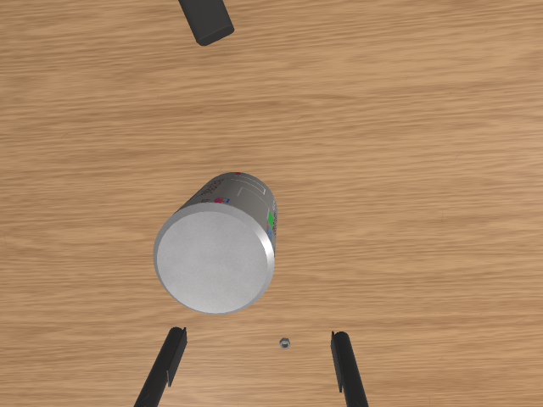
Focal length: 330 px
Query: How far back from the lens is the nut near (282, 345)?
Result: About 33.6cm
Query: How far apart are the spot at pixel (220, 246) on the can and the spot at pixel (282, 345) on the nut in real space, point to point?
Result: About 19.1cm
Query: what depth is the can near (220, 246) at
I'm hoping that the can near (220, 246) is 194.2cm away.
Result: About 19.3cm
